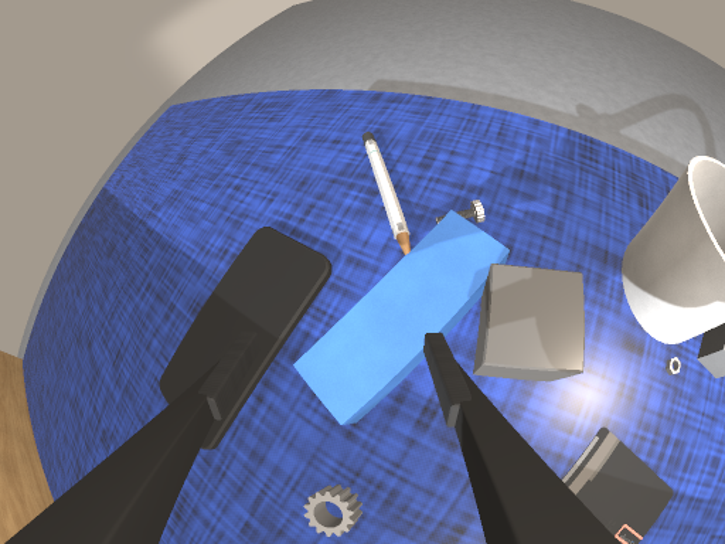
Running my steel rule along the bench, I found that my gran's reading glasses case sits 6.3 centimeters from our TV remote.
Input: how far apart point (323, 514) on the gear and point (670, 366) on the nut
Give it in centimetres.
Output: Estimated: 21.6 centimeters.
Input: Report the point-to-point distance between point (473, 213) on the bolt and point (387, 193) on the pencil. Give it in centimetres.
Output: Roughly 6 centimeters.
